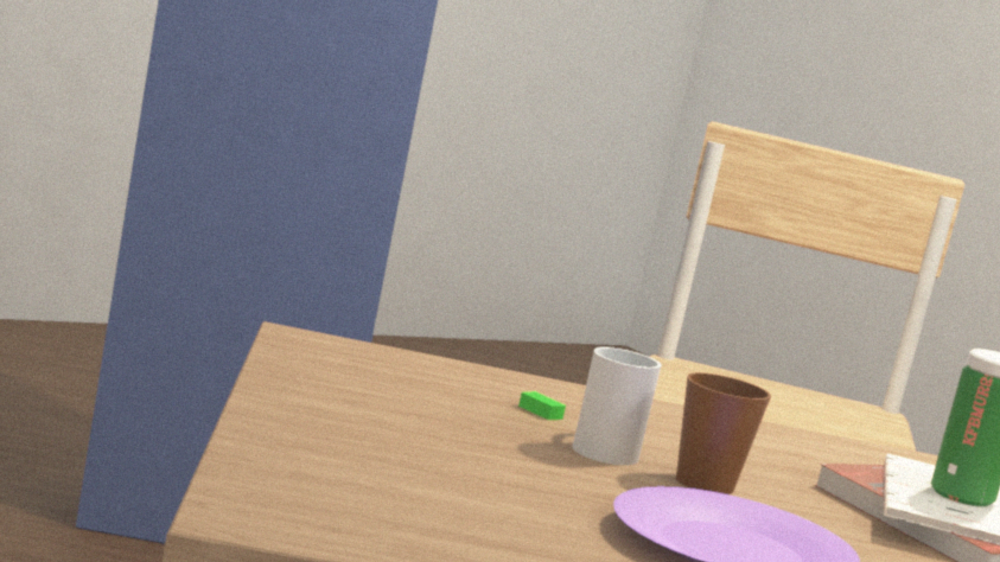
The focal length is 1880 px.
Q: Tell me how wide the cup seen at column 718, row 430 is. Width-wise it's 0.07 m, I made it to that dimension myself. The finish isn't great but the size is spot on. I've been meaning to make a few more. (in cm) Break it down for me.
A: Actual size ≈ 7.0 cm (as stated)
No estimate is needed, so the answer is 7.0 cm.
